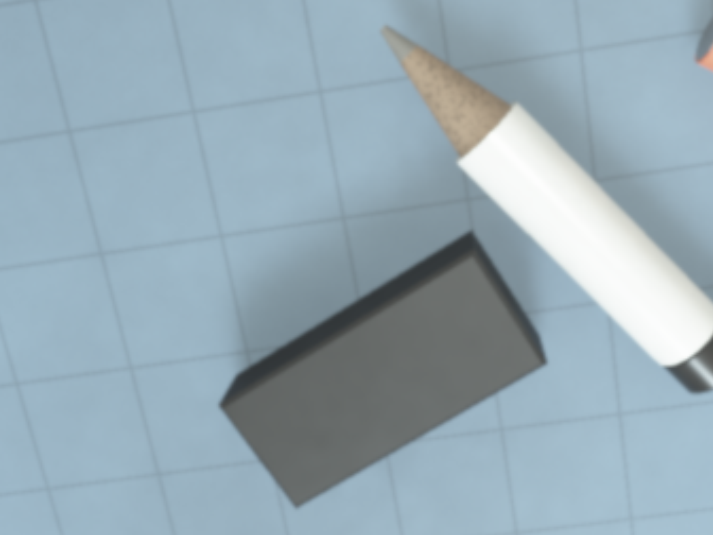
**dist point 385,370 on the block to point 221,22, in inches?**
3.3 inches.

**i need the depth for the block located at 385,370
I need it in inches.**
7.8 inches.

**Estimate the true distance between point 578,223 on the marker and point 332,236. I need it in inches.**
2.3 inches.

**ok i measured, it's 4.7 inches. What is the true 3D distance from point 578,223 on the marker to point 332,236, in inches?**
4.7 inches.

